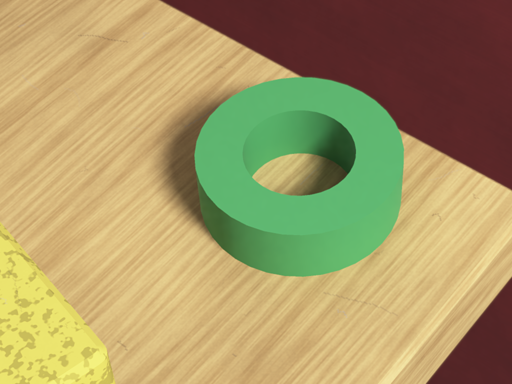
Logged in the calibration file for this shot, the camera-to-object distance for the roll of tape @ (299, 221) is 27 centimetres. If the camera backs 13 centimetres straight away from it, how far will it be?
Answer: 40 centimetres
